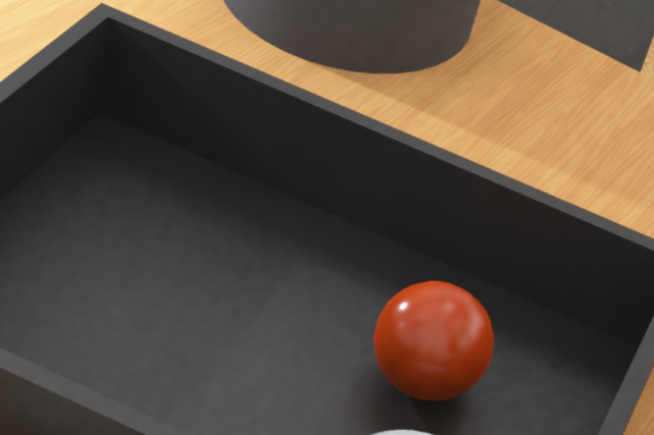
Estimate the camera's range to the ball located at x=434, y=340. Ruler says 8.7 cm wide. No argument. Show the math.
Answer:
Actual span ≈ 8.7 cm, as given
Endpoints: (383, 311), (484, 371)
Span in pixels = √((484 - 383)² + (371 - 311)²) = 117 px
Focal length ≈ 1550 px
Depth = focal length · actual span / span in pixels = 1550 · 8.7 / 117 = 115.3 cm
